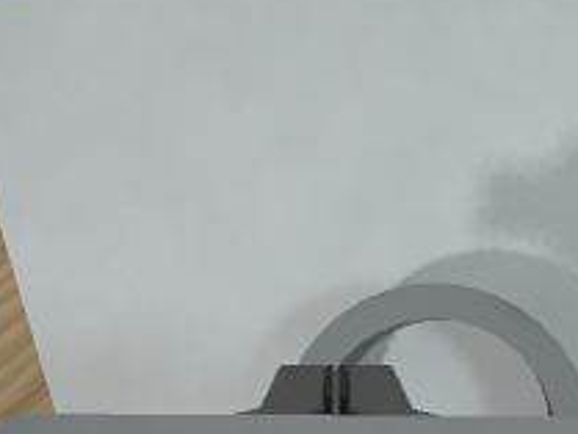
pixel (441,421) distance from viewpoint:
10.5 cm.
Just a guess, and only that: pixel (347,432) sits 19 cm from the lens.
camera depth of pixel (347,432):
10.2 cm.
